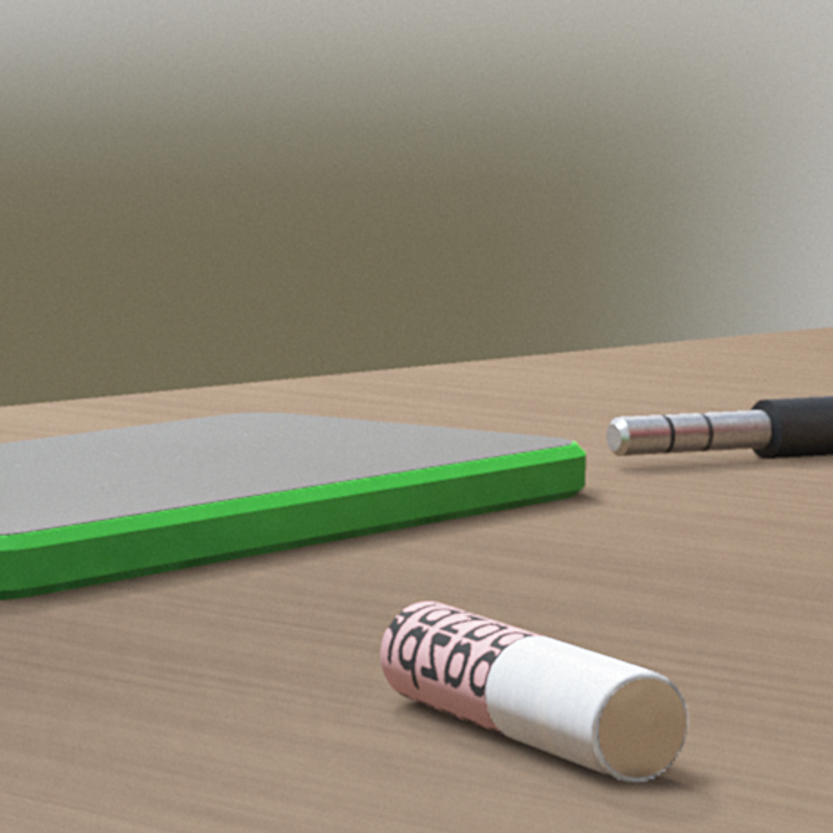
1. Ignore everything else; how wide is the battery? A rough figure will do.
about 1 centimeter
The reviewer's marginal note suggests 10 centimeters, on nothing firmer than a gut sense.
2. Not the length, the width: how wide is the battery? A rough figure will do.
about 1 centimeter
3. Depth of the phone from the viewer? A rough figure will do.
about 44 centimeters
